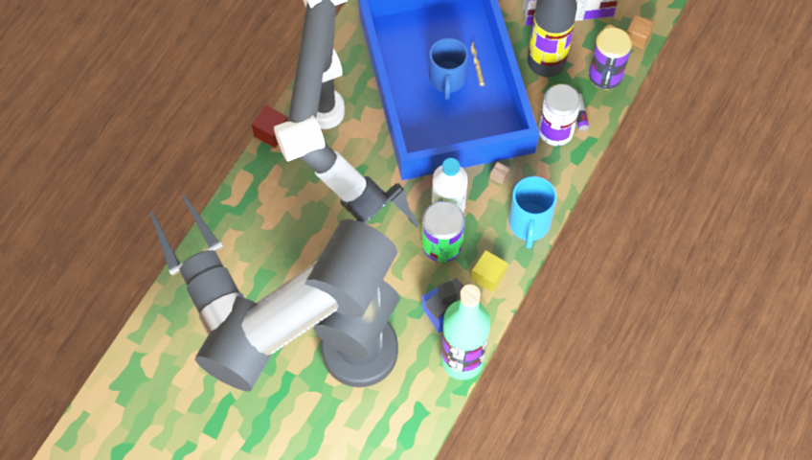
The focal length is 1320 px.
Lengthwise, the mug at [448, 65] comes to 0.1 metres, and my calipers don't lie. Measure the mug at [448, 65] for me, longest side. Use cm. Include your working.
True size ≈ 10.0 cm (as stated)
So the length is 10.0 cm.
